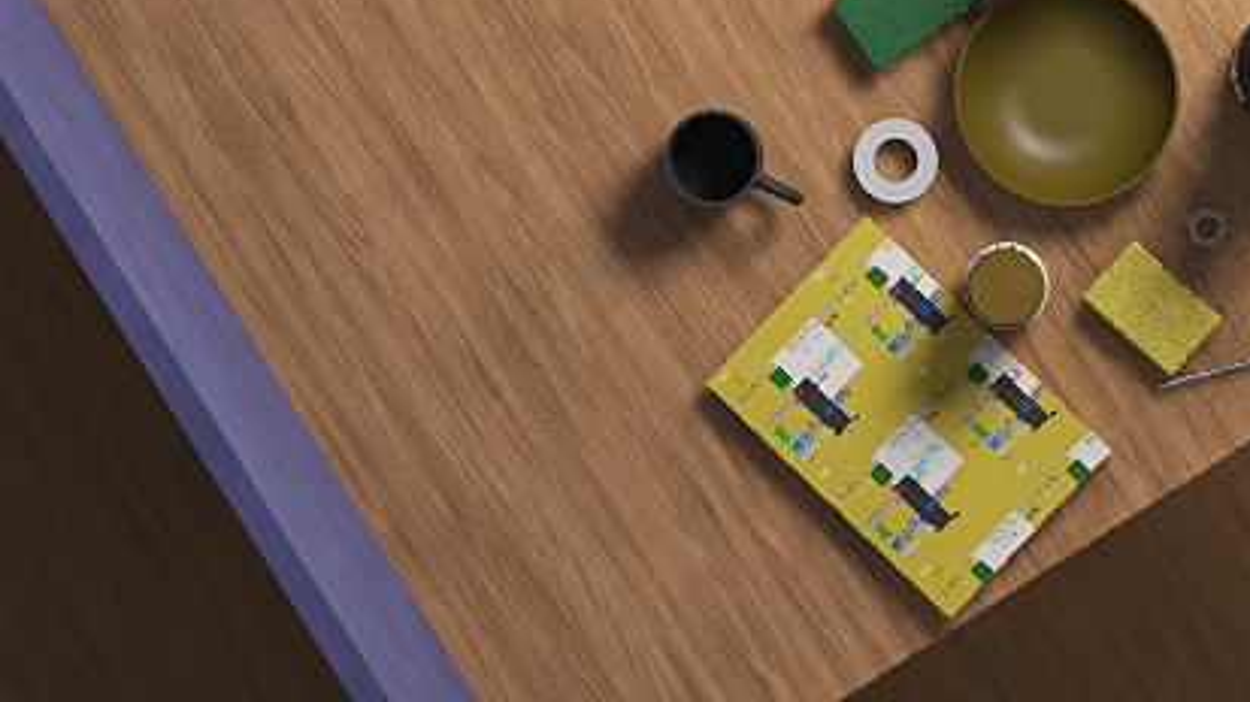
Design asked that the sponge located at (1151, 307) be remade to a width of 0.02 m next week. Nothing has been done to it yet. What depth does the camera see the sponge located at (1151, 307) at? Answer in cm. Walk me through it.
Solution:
Real size ≈ 5.2 cm
Edges: (1127, 334), (1176, 280)
Size in the image = √((1176 − 1127)² + (334 − 280)²) = 73 px
Focal length ≈ 7080 px
Depth = focal length × real size ÷ size in the image = 7080 × 5.2 ÷ 73 = 504.3 cm
